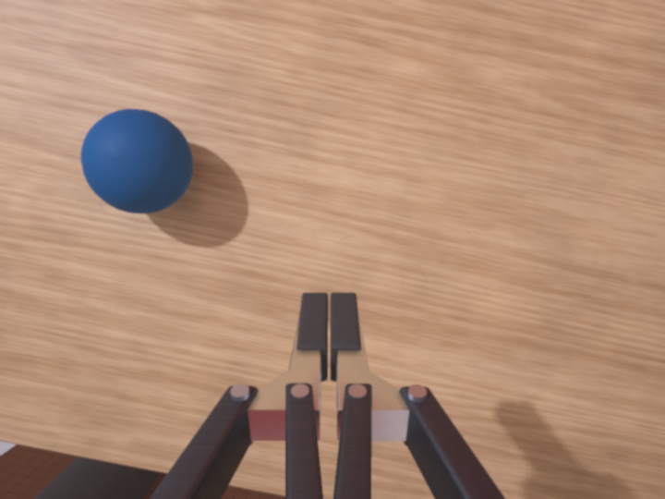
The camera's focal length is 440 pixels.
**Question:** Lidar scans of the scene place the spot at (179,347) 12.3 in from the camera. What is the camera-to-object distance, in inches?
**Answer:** 12.3 in

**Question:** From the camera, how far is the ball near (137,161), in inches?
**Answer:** Approximately 9.7 in

